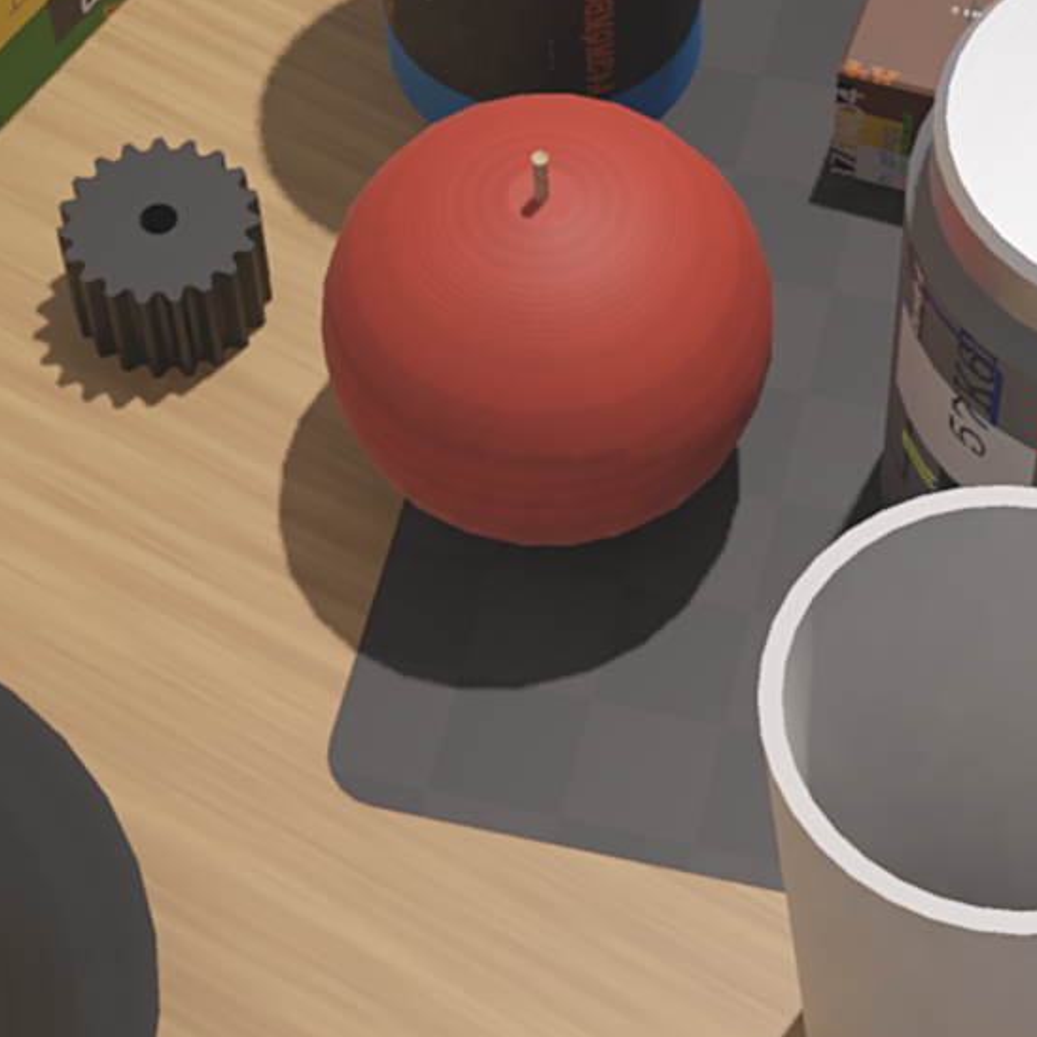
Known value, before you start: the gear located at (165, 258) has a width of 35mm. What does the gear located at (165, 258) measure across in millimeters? 35
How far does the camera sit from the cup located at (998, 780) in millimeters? 568
